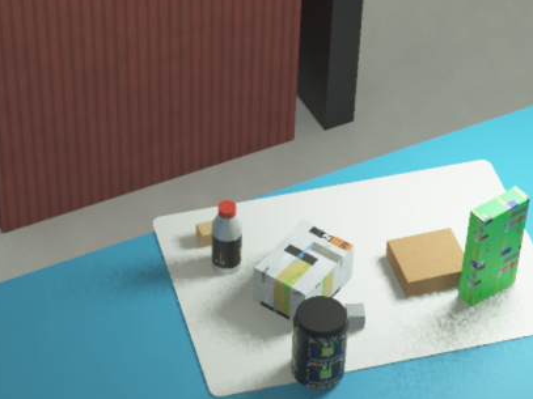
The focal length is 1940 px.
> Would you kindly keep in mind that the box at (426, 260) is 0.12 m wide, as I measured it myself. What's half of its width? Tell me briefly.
That would be 0.06 m.
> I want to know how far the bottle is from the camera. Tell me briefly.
Depth: 3.2 m.
